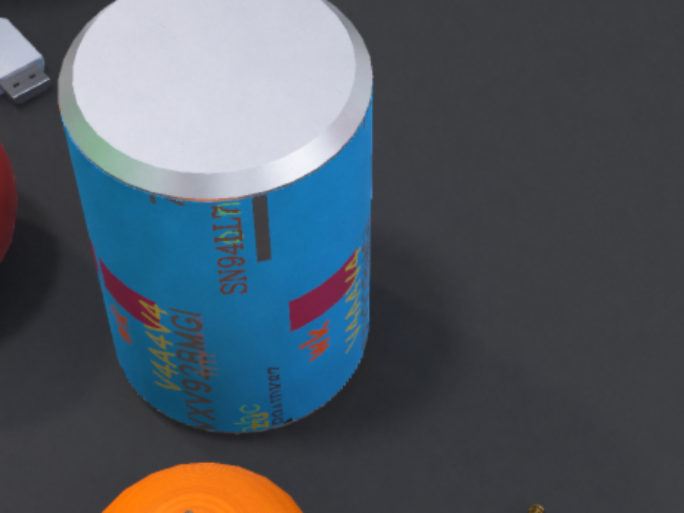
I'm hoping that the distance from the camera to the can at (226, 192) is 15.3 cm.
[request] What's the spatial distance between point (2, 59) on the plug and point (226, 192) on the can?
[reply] 19.2 cm
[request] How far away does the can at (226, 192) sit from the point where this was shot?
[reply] 32.6 cm
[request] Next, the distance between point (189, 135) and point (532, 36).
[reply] 20.6 cm
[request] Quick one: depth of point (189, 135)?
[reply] 33.2 cm
